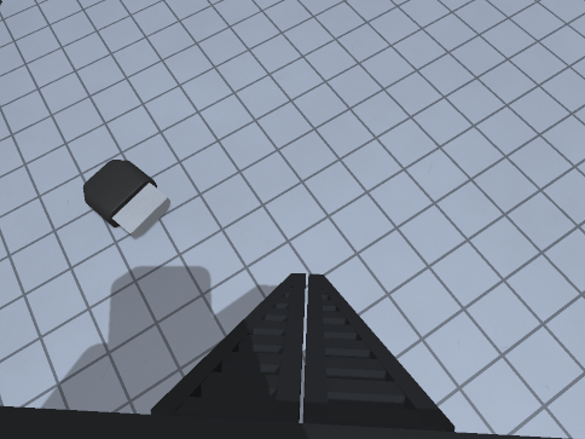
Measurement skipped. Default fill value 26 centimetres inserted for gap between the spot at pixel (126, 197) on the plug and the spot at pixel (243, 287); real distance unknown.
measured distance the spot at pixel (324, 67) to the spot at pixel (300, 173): 6.5 centimetres
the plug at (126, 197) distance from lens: 18.4 centimetres
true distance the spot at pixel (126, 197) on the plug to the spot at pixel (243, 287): 6.3 centimetres
